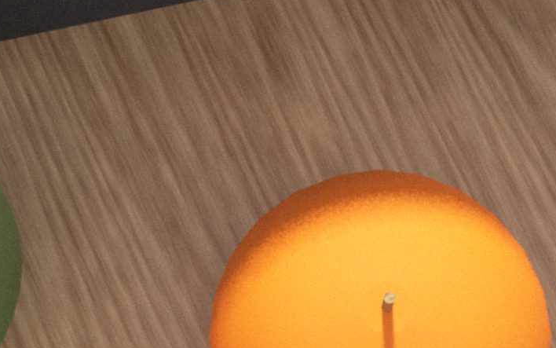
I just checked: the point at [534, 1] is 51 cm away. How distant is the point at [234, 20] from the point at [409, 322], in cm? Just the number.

12.3

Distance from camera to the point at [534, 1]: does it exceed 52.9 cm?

no

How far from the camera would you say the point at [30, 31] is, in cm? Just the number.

50.5

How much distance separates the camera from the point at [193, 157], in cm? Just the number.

49.9

